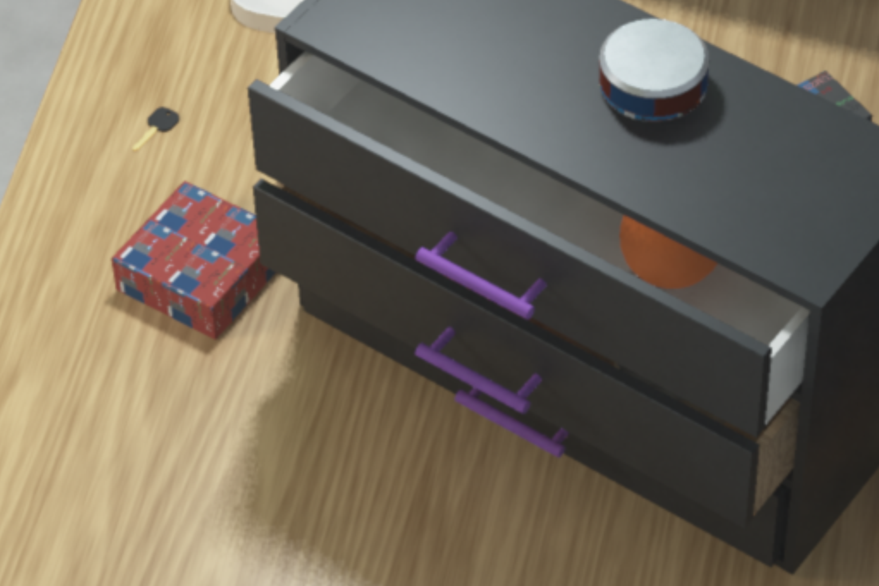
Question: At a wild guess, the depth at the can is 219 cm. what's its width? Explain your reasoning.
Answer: Distance ≈ 249.2 cm
Edge pixels: (599, 70), (707, 70)
Span in pixels = 707 - 599 = 108 px
Focal length ≈ 3230 px
Physical span = distance × span in pixels / focal length = 249.2 × 108 / 3230 = 8.3 cm
